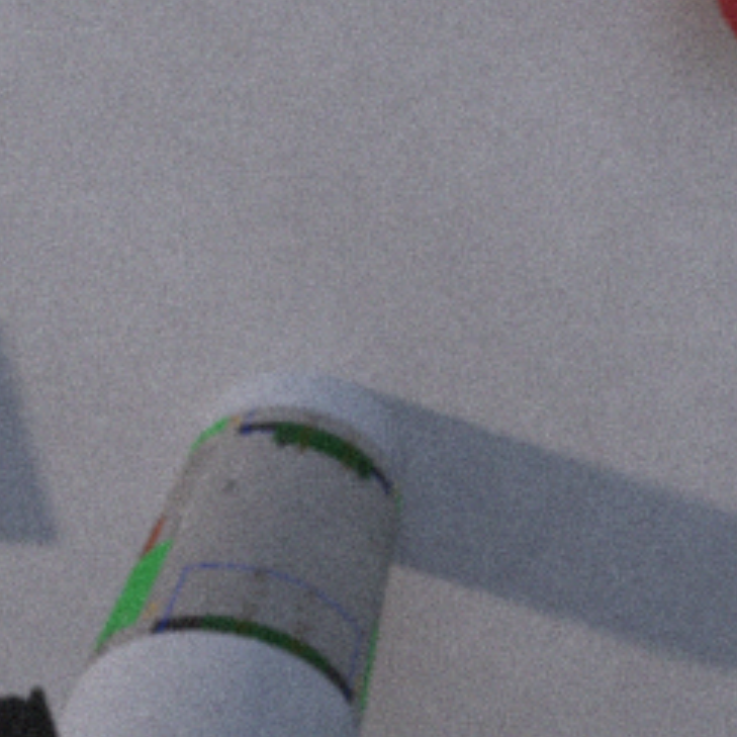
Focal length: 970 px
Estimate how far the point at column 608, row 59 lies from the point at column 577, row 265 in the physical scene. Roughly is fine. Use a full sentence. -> A straight line from the point at column 577, row 265 to the point at column 608, row 59 would be 5 centimetres long.
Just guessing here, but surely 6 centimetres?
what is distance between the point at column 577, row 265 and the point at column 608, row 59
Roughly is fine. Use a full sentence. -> The Euclidean distance from the point at column 577, row 265 to the point at column 608, row 59 measures 5 centimetres.
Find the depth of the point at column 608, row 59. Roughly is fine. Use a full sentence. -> The distance between the lens and the point at column 608, row 59 is 20 centimetres.
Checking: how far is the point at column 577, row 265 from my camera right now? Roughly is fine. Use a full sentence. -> The z-distance from the camera to the point at column 577, row 265 is 22 centimetres.
